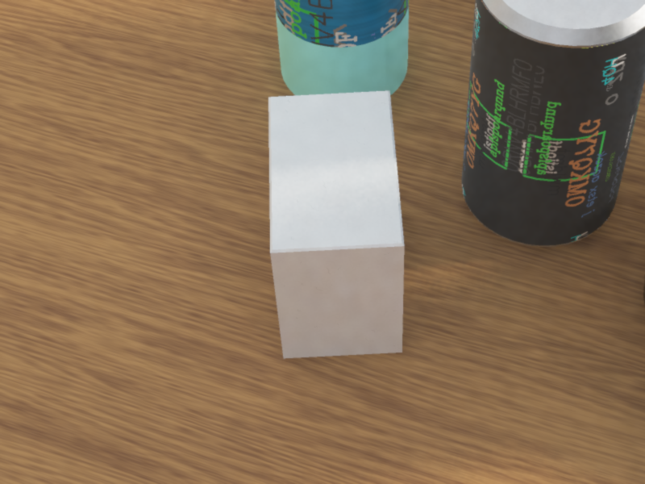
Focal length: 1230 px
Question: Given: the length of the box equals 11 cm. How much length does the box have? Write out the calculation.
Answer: Actual size = 11.0 cm (given)
There's nothing to calculate: the length is 11.0 cm.
